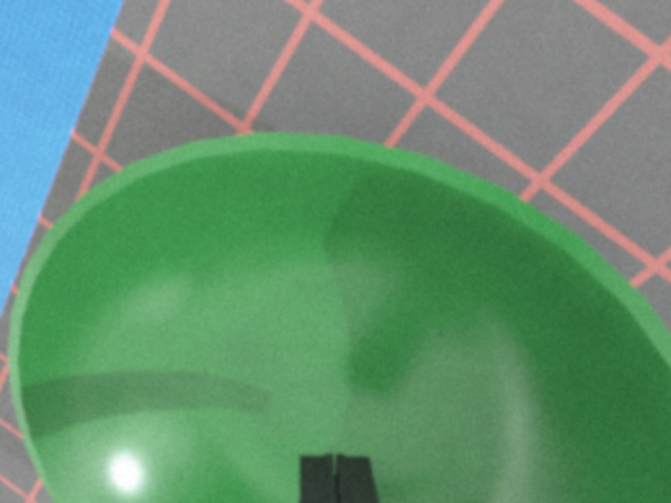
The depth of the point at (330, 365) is 0.17 metres.
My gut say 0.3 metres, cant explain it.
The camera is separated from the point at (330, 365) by 0.17 metres.
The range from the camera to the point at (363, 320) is 0.16 metres.
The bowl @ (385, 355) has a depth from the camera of 0.16 metres.
